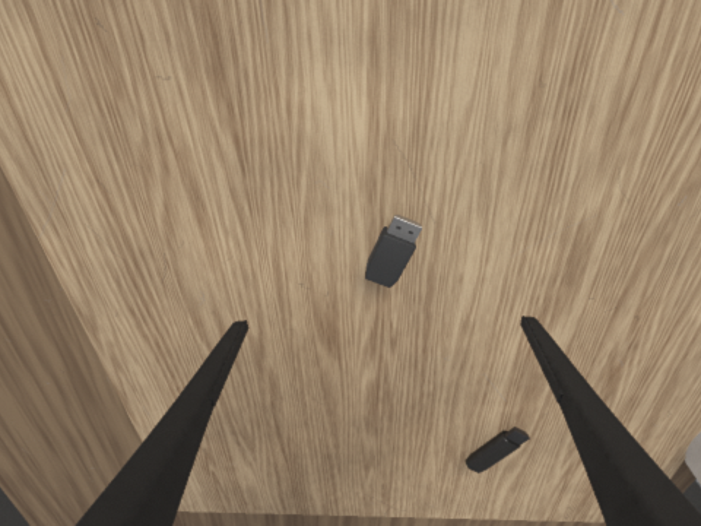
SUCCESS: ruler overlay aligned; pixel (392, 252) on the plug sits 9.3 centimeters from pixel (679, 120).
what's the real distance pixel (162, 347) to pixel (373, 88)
13.6 centimeters
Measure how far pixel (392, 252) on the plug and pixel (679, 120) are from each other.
9.3 centimeters
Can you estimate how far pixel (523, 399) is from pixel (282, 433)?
11.8 centimeters
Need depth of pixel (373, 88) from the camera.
10.9 centimeters
